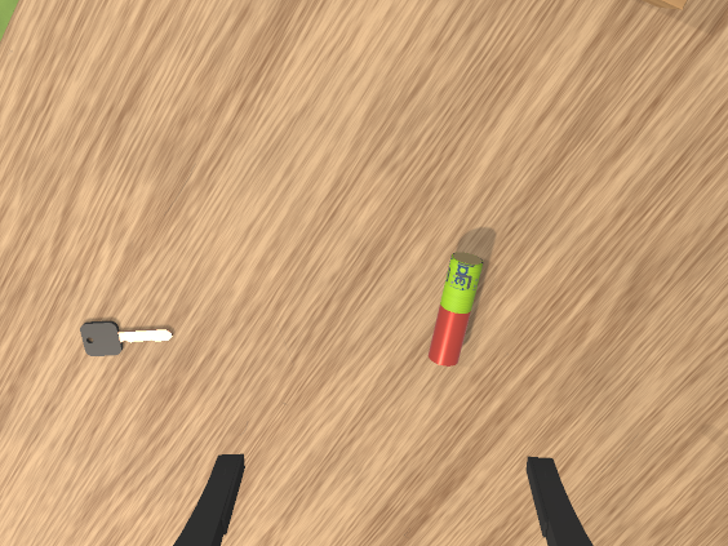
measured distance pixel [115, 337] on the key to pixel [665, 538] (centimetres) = 38.5
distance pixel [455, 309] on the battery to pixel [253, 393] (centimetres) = 13.8
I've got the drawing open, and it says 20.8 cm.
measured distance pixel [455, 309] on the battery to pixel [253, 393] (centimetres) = 20.8
